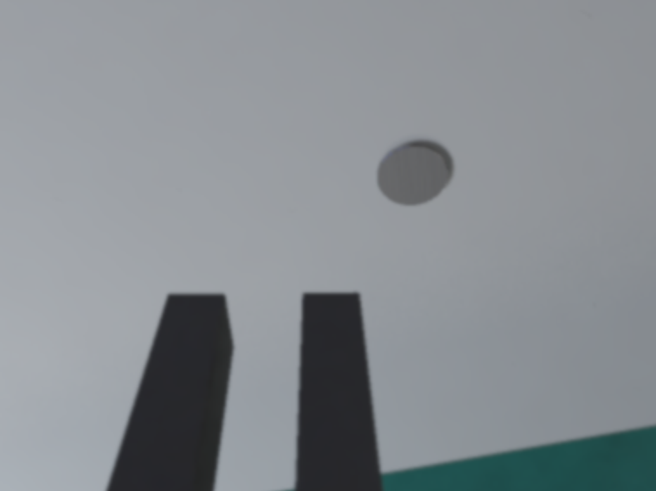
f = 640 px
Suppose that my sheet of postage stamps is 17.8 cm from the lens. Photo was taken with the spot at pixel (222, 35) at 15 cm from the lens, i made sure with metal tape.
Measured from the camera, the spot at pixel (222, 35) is 15 cm away.
